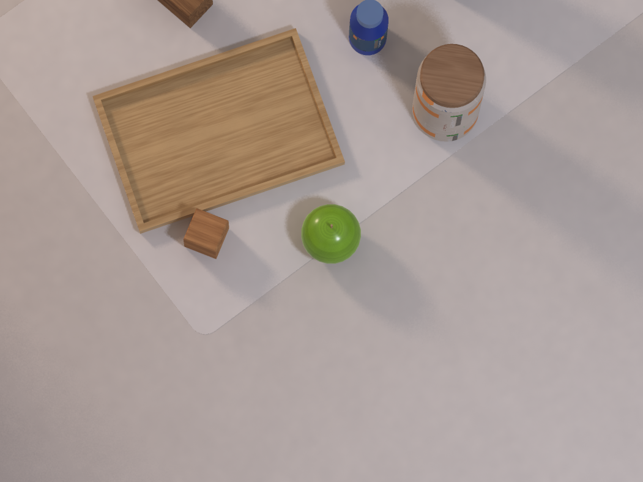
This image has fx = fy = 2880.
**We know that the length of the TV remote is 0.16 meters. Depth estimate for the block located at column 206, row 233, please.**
Somewhere near 3.22 meters.

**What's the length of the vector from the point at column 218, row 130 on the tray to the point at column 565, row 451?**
Looks like 0.54 meters.

